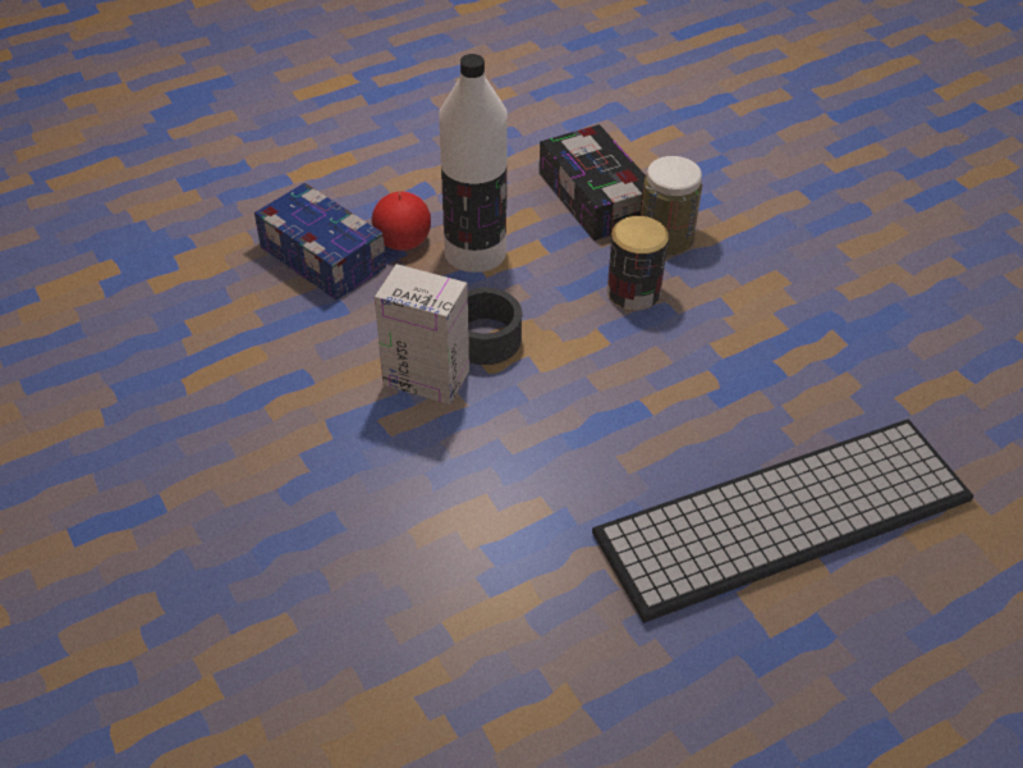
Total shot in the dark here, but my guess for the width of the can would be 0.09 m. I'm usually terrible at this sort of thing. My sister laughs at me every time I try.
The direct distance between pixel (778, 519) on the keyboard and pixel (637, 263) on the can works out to 0.39 m.
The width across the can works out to 0.07 m.
